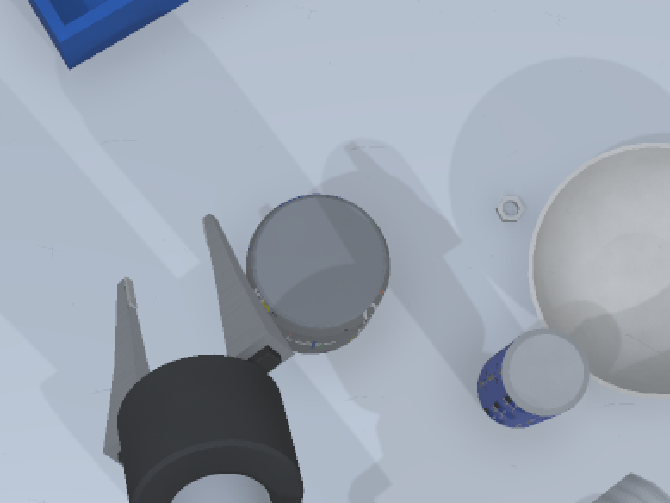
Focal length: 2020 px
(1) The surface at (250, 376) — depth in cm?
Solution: 90.8cm
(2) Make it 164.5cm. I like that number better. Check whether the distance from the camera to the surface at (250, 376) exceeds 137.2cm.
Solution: no
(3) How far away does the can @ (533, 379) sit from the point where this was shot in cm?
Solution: 121.9cm
